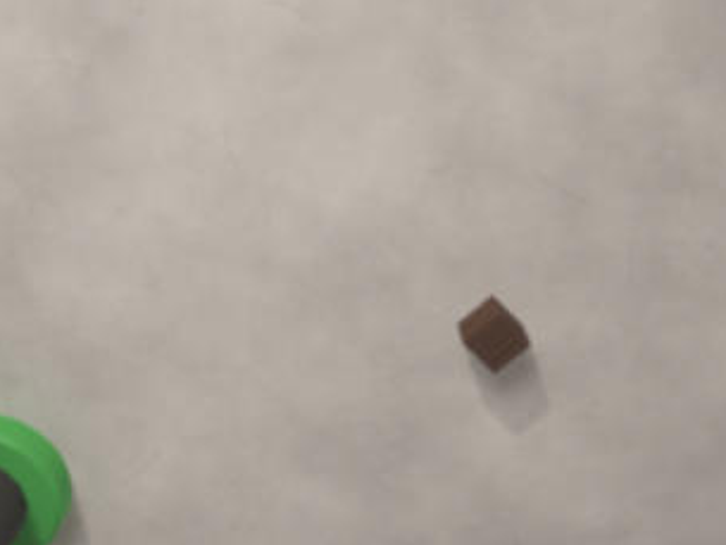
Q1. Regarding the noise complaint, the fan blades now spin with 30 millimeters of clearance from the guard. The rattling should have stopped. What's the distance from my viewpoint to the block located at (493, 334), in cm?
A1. 40.3 cm.

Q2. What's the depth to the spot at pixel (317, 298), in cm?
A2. 42.2 cm.

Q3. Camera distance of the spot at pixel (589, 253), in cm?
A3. 41.2 cm.

